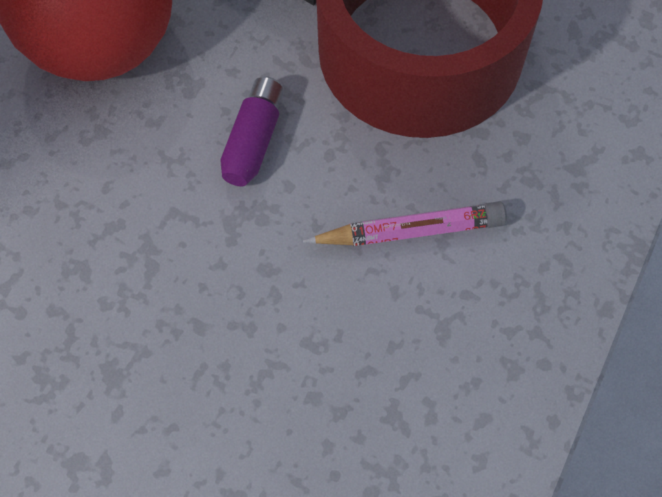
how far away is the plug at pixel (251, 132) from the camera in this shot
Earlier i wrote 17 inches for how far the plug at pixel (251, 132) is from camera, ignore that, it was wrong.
15.1 inches.
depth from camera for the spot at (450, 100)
14.8 inches.
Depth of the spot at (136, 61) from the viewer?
15.4 inches.
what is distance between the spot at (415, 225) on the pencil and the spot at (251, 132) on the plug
3.2 inches.
